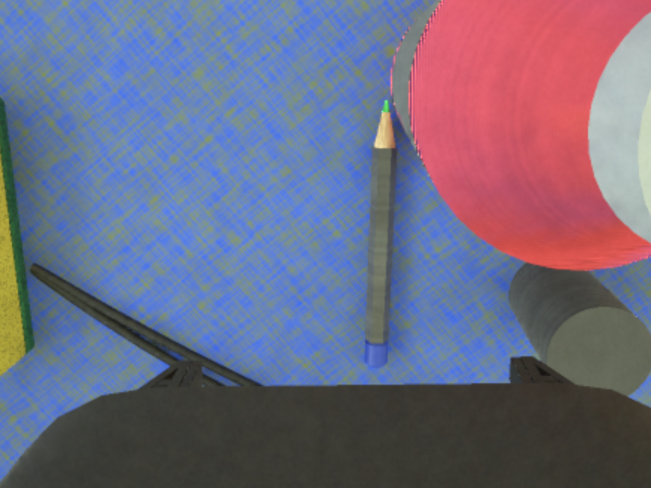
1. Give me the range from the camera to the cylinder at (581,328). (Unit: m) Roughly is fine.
0.19 meters
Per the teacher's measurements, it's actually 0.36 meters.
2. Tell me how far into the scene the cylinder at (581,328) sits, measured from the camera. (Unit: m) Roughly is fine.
0.36 meters
